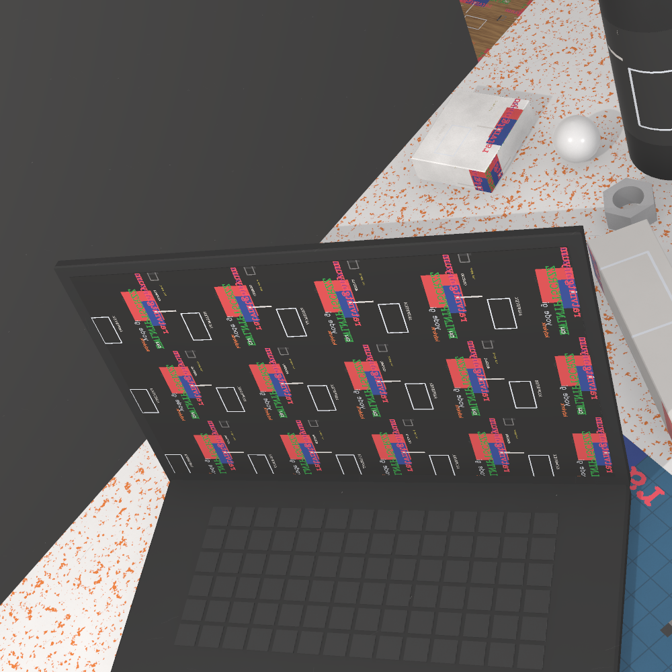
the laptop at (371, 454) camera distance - 0.88 m
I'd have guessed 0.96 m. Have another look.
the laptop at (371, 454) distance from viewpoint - 0.88 m
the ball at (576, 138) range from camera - 1.01 m
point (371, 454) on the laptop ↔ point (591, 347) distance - 0.2 m
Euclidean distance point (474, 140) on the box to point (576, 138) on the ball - 0.09 m
